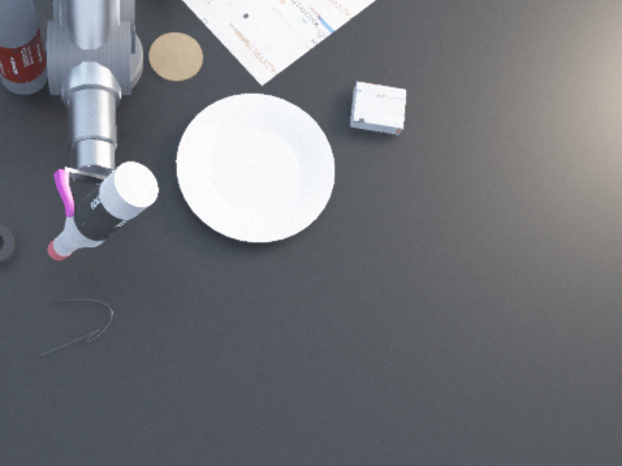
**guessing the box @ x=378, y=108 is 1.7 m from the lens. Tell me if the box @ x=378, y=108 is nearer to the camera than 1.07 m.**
no

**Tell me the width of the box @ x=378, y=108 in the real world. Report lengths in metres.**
0.08

